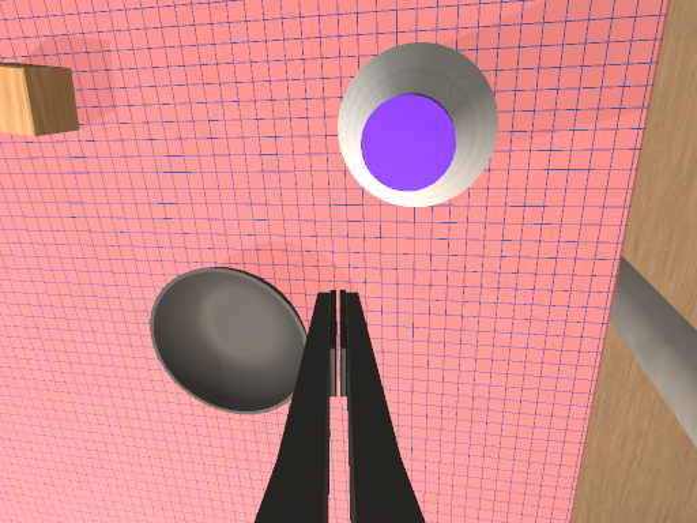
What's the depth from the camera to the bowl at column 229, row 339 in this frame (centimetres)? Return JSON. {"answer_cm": 36.5}
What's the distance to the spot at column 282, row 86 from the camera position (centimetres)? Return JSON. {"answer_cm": 28.8}
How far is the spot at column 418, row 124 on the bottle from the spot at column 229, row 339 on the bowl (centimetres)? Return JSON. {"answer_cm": 27.3}
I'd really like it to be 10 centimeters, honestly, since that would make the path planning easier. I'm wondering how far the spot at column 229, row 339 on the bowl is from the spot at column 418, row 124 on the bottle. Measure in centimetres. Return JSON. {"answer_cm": 27.3}
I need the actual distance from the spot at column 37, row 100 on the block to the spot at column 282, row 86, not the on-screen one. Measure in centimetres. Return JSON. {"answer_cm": 15.4}
